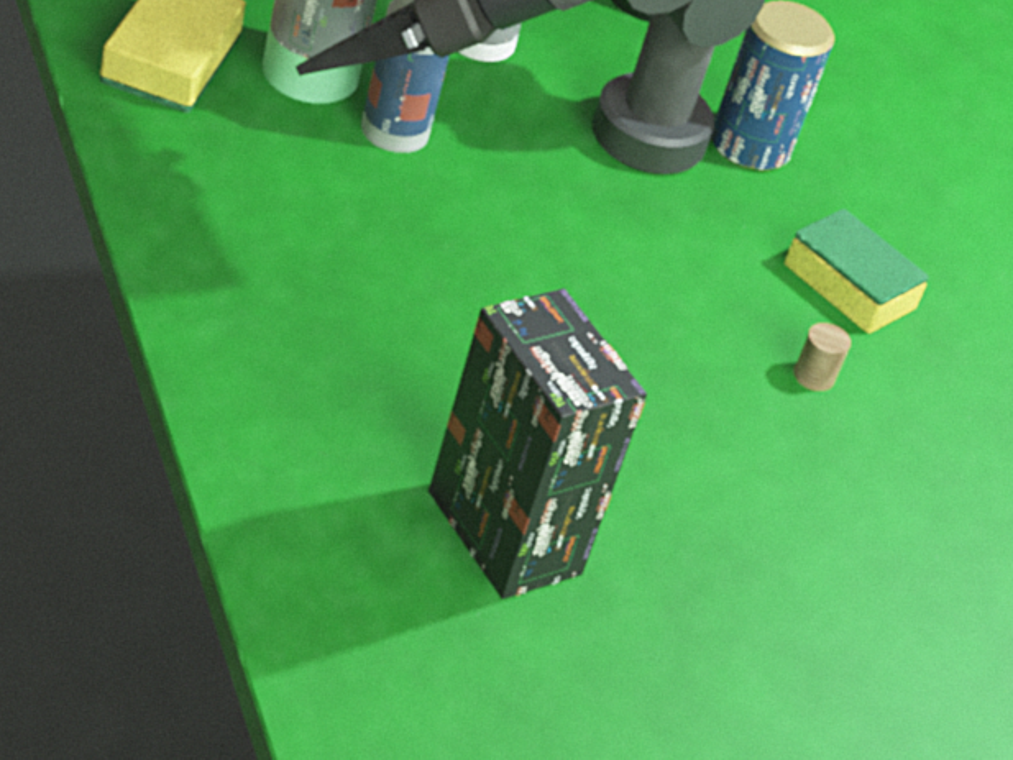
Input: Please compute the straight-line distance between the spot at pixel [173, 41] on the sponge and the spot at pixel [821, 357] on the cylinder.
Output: 0.54 metres.
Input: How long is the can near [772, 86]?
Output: 0.13 metres.
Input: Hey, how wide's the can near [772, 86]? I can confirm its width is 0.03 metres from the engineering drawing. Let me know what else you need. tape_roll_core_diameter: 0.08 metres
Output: 0.03 metres.
